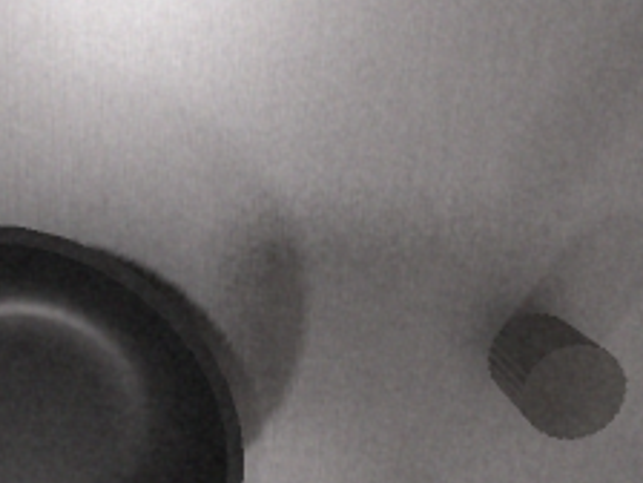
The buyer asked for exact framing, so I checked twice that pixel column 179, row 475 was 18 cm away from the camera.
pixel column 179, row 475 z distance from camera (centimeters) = 18
